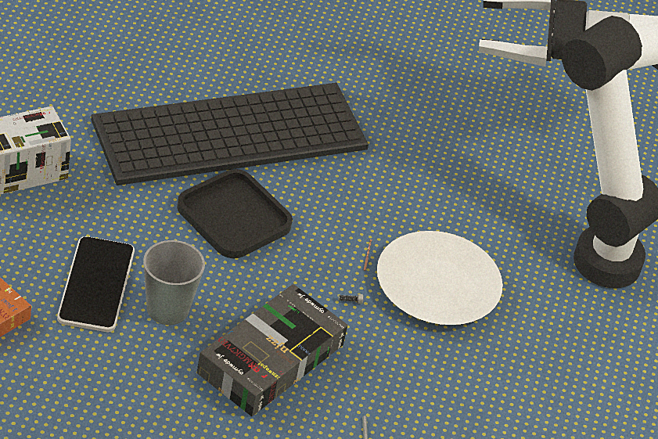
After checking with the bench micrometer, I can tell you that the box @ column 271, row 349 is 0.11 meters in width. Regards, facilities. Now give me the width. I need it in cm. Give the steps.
Real span = 11.0 cm, as given
Answer: 11.0 cm
